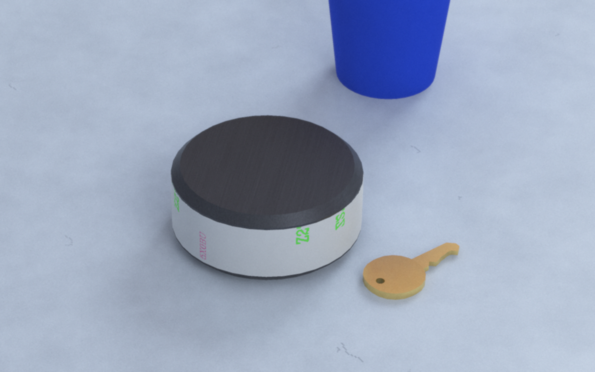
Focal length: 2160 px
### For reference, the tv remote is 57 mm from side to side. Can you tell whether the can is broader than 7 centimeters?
Yes.

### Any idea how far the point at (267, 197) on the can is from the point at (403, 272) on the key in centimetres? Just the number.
6.9

